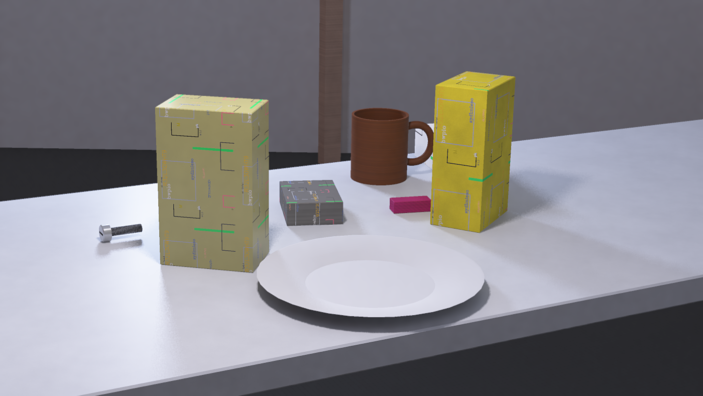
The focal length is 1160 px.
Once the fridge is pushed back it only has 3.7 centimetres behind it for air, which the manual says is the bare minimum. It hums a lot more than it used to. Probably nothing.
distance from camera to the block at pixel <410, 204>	137.6 centimetres
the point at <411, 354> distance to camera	105.4 centimetres
